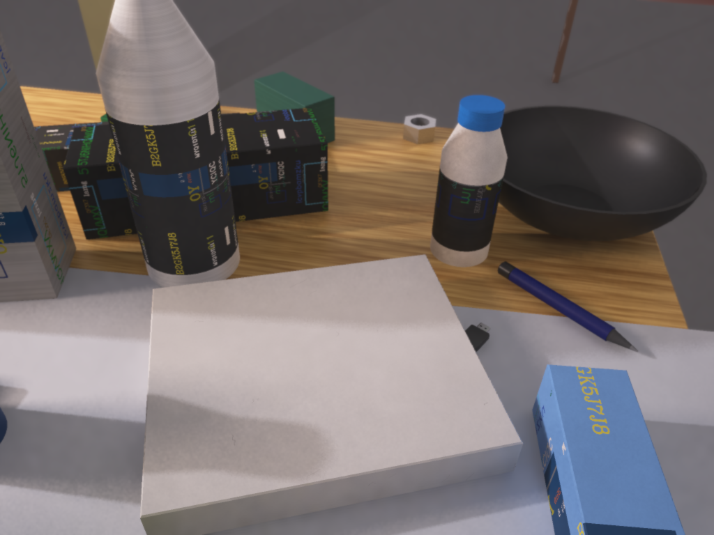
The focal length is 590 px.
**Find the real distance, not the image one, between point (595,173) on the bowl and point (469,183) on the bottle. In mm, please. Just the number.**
204

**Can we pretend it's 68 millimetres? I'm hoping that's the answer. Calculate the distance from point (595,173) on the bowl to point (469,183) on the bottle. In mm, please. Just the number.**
204

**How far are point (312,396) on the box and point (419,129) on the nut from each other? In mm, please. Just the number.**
361

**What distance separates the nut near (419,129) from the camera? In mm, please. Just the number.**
603

